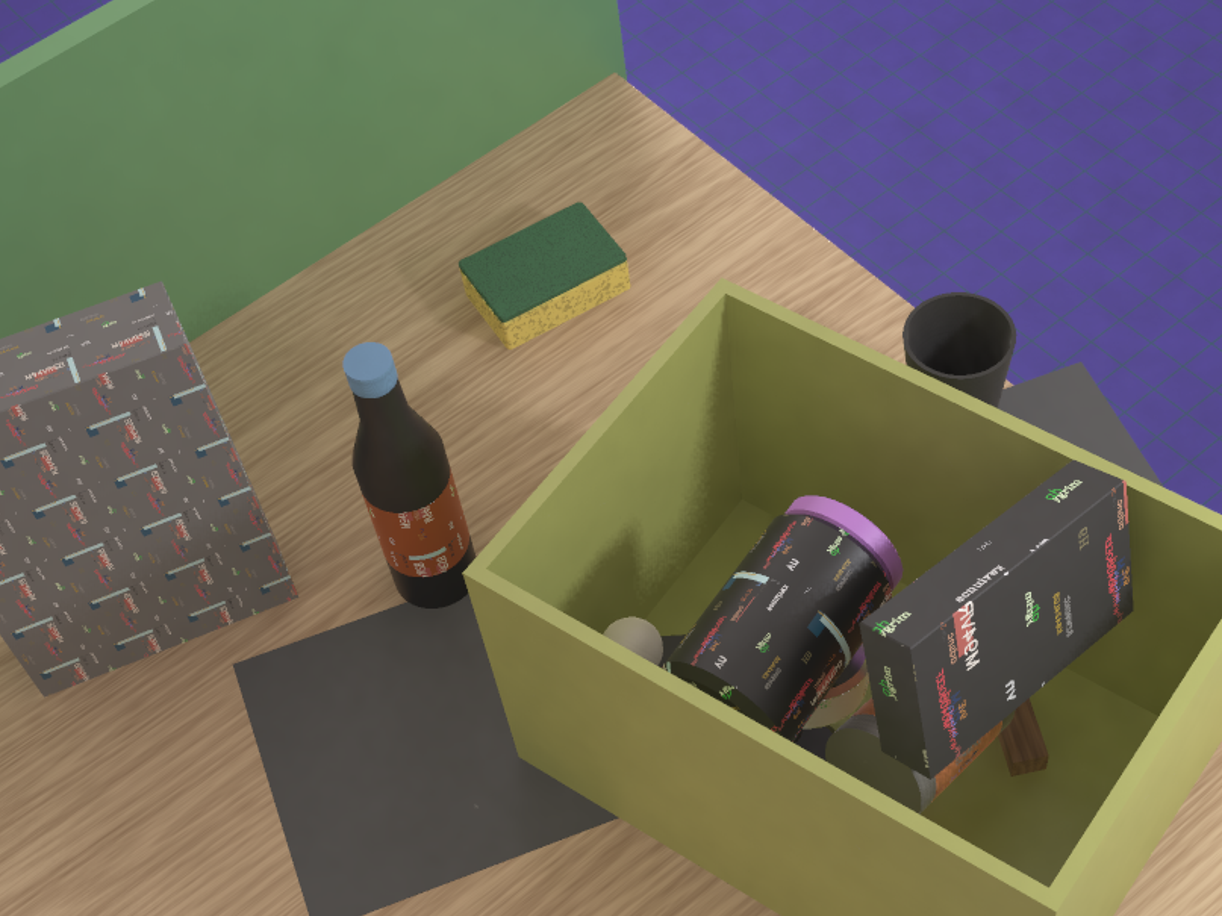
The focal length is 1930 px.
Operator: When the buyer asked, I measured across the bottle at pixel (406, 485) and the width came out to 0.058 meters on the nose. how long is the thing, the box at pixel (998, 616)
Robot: around 0.19 meters
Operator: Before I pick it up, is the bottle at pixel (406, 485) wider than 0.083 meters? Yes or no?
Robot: no
